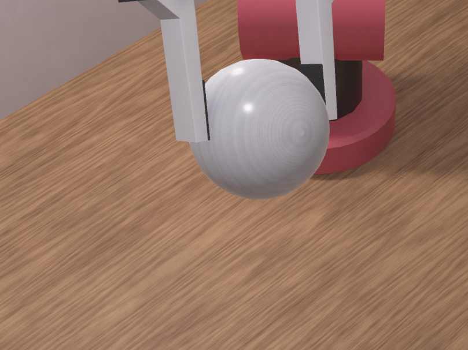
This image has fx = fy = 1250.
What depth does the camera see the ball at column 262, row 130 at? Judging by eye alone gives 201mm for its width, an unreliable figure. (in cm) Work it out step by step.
Actual span ≈ 4.9 cm
Opposite edges: (208, 115), (326, 147)
Apparent span = √((326 - 208)² + (147 - 115)²) = 122 px
Depth = focal length × actual span / apparent span = 1250 × 4.9 / 122 = 50.2 cm
